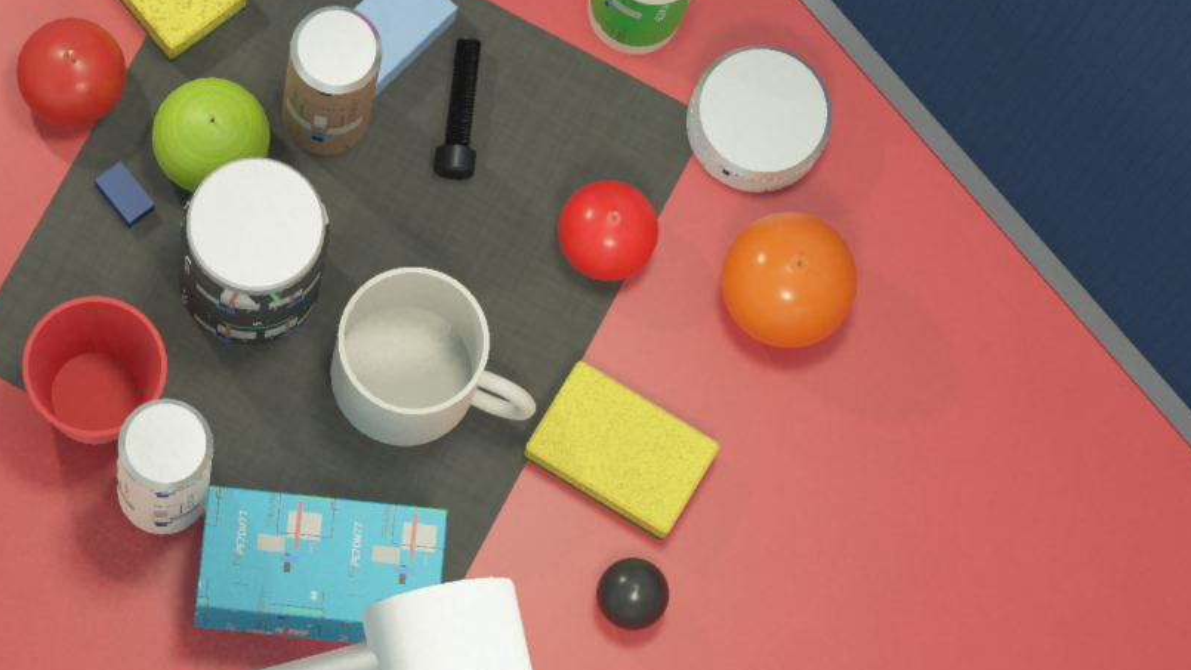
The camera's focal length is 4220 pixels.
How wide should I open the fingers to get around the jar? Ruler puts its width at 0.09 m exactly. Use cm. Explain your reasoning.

True span = 9.0 cm (from the question)
So the width is 9.0 cm.
